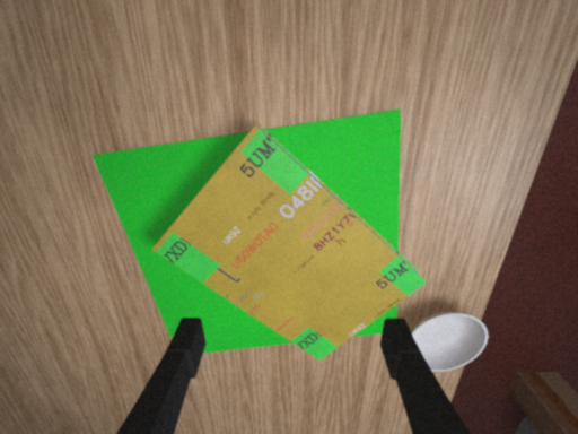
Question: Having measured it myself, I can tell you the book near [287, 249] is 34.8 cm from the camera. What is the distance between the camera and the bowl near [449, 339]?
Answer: 44.2 cm

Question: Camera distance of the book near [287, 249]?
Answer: 34.8 cm

